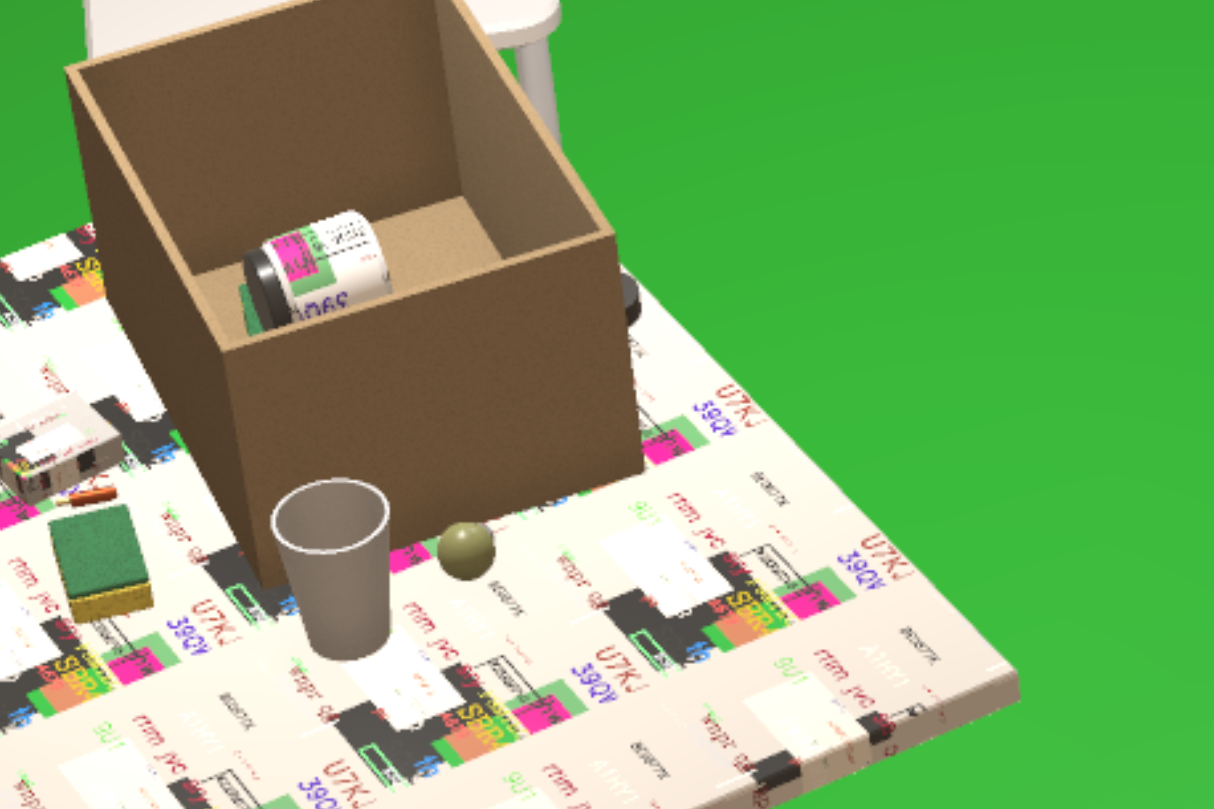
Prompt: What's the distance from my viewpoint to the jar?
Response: In camera coordinates, the jar has a depth of 5.34 meters.

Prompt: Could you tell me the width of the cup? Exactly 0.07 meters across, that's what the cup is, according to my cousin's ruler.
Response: Edge to edge, the cup spans 0.07 meters.

